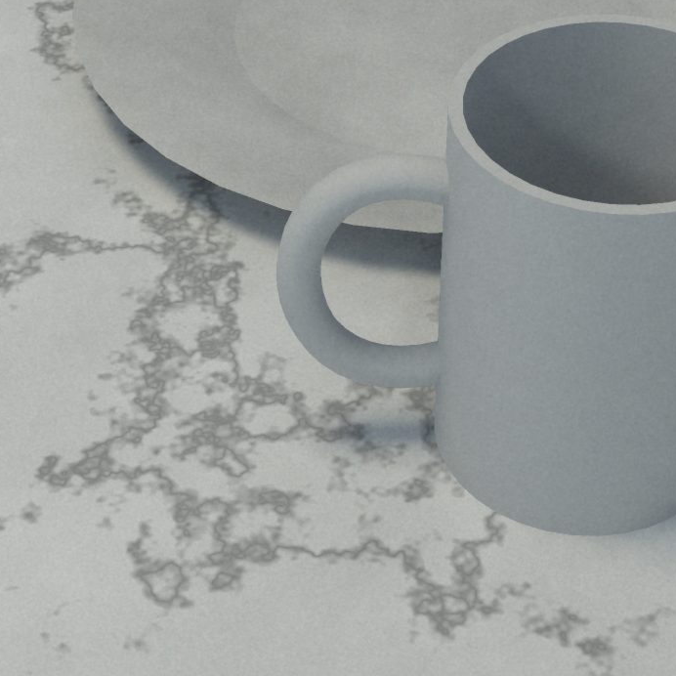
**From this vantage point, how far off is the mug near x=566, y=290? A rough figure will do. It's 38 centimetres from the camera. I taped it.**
38 centimetres

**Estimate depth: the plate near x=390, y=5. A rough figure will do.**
about 58 centimetres

